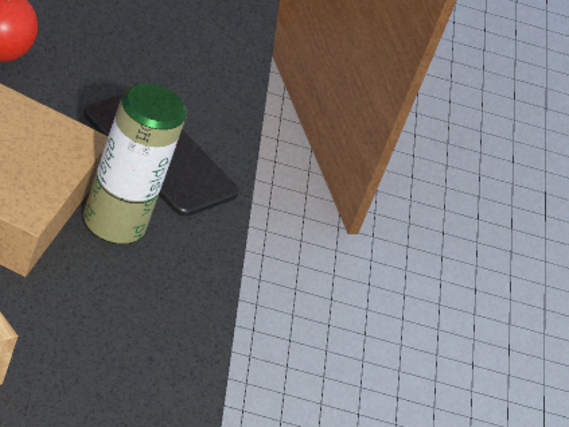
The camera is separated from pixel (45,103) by 2.32 meters.
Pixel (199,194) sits 2.28 meters from the camera.
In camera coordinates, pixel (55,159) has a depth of 2.2 meters.
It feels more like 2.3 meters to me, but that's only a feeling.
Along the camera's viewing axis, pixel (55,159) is 2.2 meters out.
